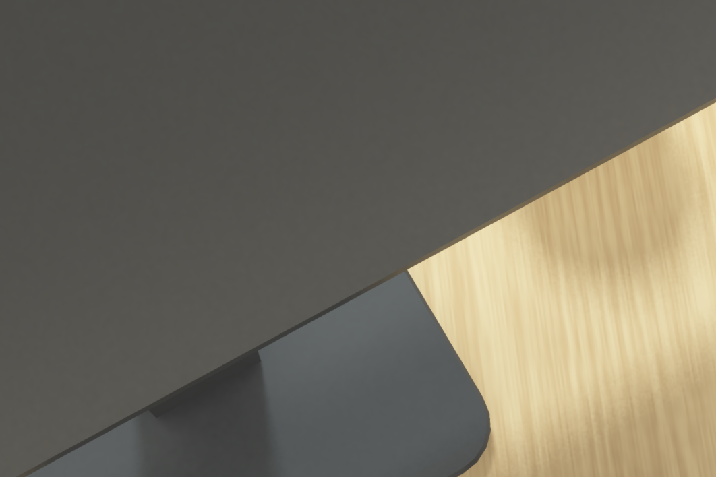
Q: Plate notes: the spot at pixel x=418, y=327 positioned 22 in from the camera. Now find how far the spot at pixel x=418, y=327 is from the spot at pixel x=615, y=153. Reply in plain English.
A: It comes to 4.9 in.
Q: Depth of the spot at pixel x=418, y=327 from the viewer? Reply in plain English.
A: According to the information above, 22 in.
